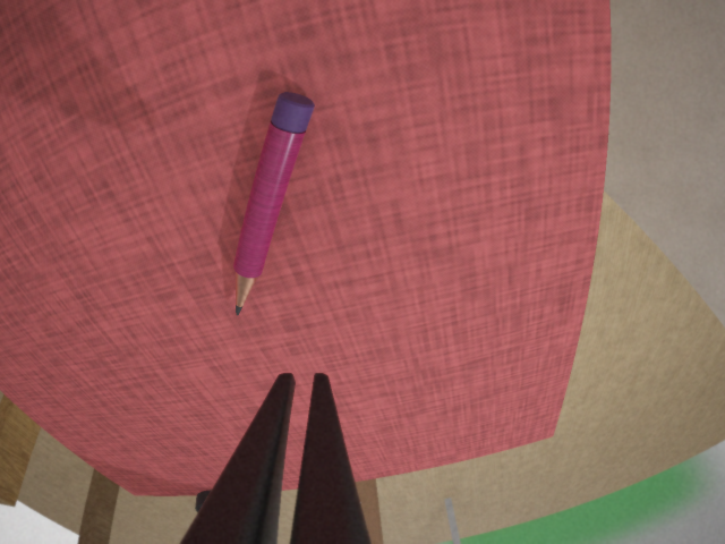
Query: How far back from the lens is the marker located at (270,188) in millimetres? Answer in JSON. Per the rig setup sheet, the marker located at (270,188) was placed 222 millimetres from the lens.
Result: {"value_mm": 222}
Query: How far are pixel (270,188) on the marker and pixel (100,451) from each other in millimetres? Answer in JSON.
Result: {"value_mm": 483}
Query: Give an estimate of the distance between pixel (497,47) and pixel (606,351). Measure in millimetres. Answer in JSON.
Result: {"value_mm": 2404}
